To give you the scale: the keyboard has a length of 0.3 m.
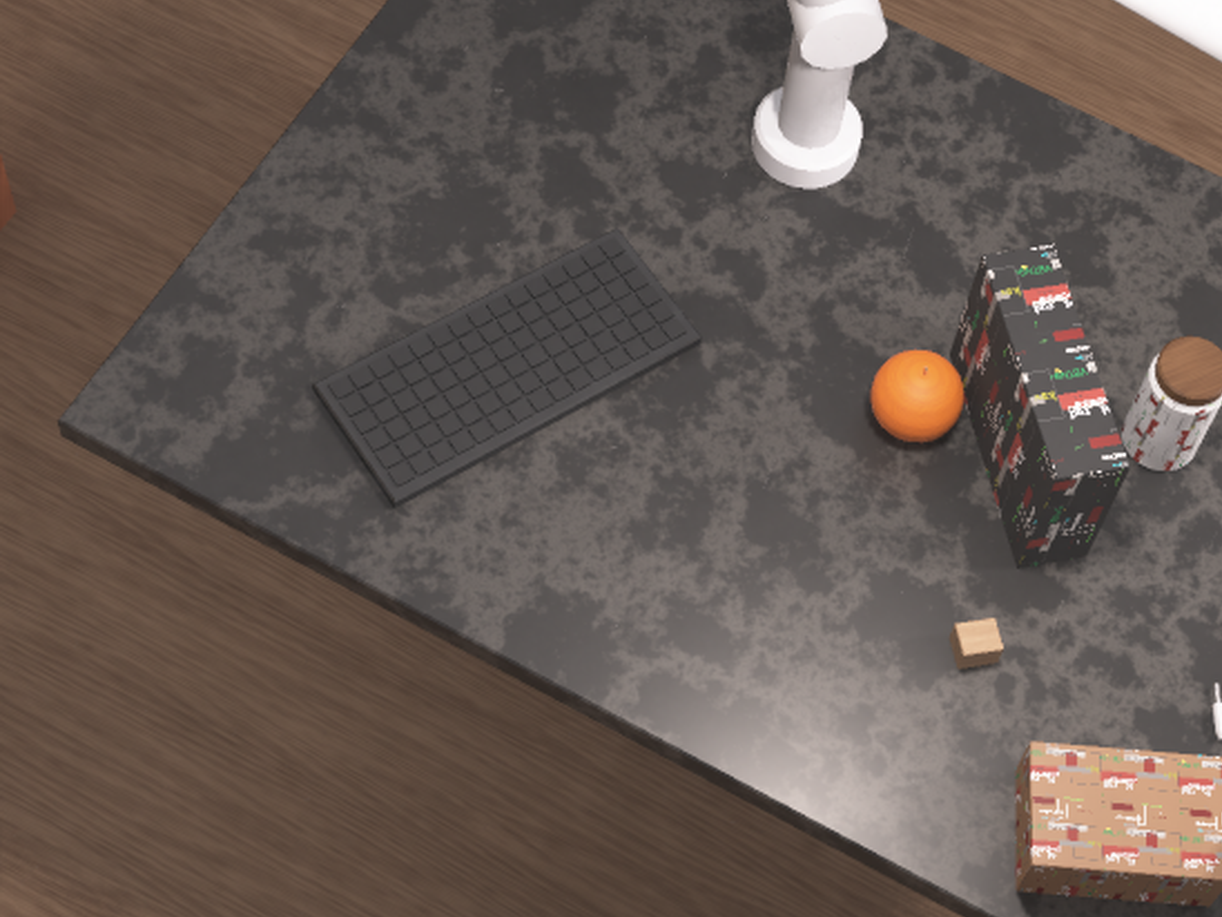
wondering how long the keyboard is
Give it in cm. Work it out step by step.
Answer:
Actual size ~ 30.0 cm, as given
No estimate is needed, so the answer is 30.0 cm.
